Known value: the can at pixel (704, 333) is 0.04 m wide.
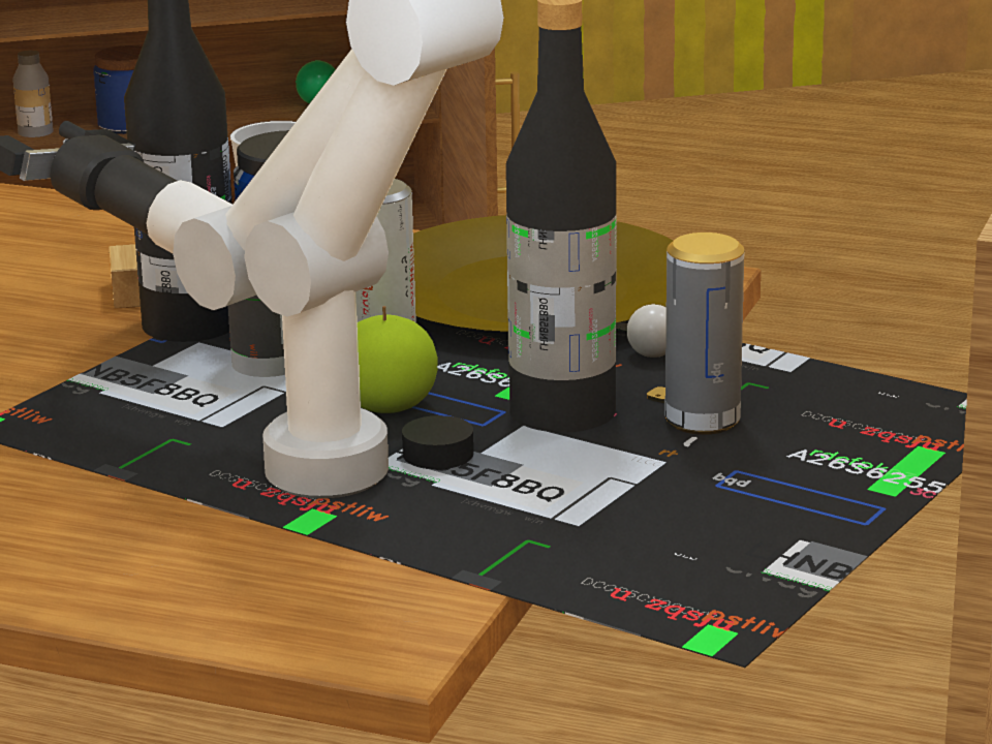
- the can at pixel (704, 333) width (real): 0.04 m.
